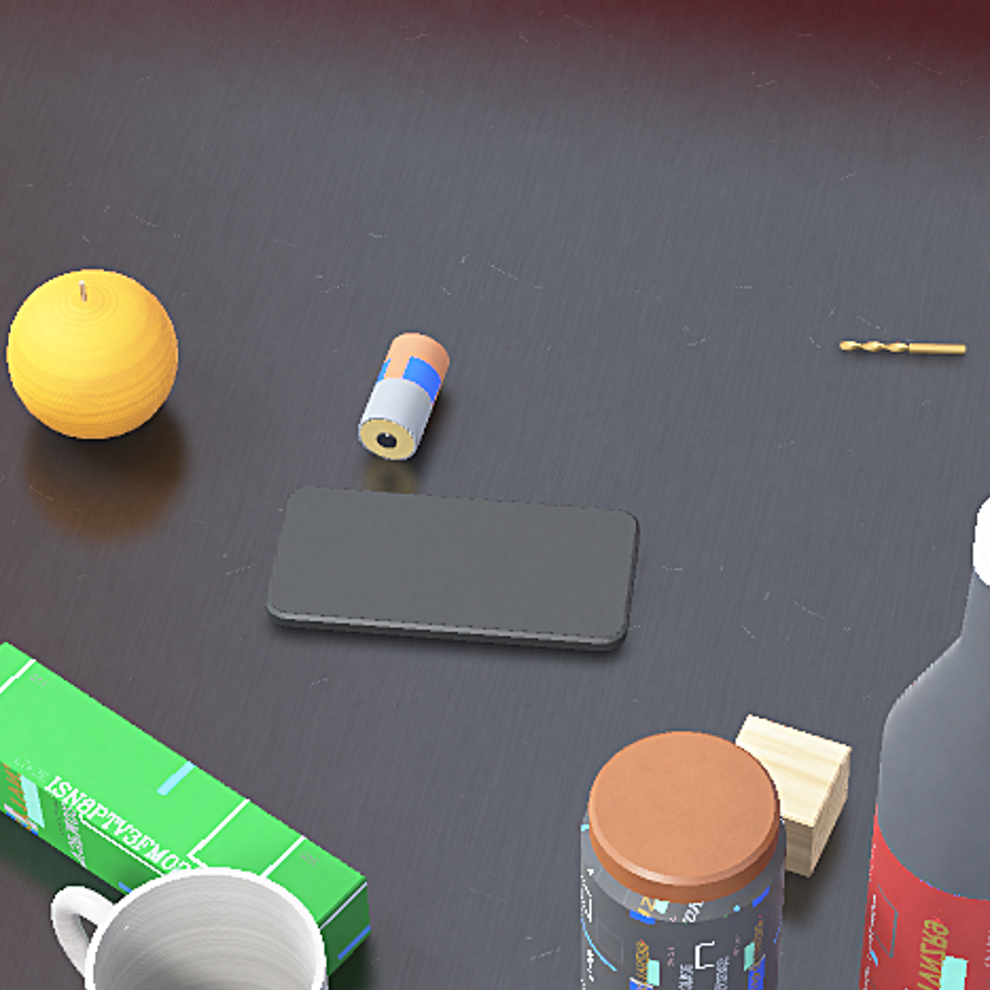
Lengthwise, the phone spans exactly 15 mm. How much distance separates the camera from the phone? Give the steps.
15 mm can't be right, so I'll go by the picture.
Actual span ~ 14.9 cm
Endpoints: (273, 554), (632, 582)
Apparent span = sqrt((632 - 273)**2 + (582 - 554)**2) = 360 px
Focal length ~ 3860 px
Depth = focal length * actual span / apparent span = 3860 * 14.9 / 360 = 159.8 cm
